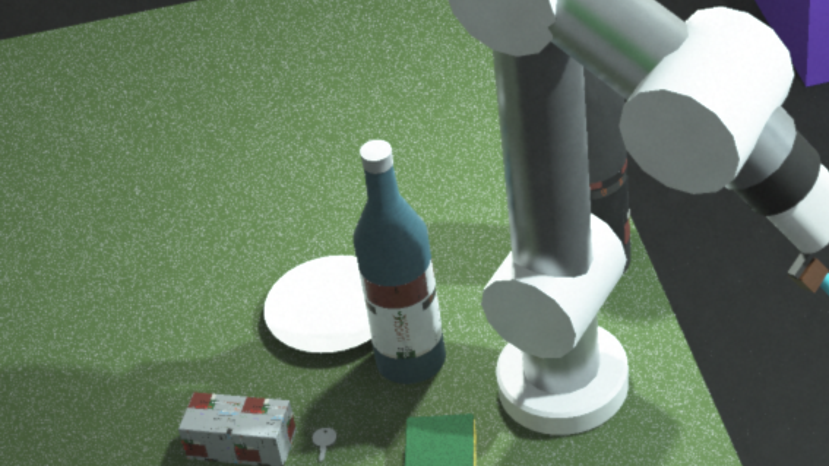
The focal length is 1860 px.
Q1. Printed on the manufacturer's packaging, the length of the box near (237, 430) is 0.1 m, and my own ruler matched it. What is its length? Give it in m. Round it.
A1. 0.1

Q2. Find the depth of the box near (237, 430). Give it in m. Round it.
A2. 1.6

